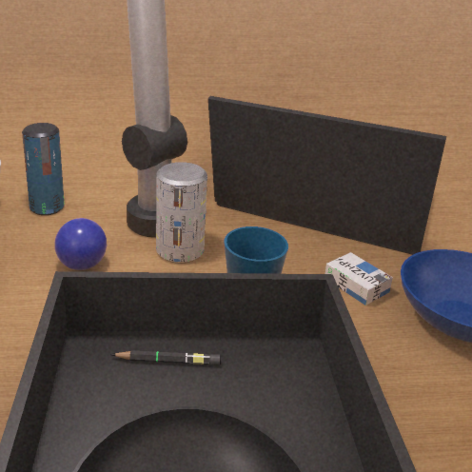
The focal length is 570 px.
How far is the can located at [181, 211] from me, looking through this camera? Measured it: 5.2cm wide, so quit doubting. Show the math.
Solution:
Physical size = 5.2 cm (your figure)
Edges: (156, 212), (205, 212)
Size in pixels = 205 − 156 = 49 px
Depth = focal length × physical size ÷ size in pixels = 570 × 5.2 ÷ 49 = 60.5 cm
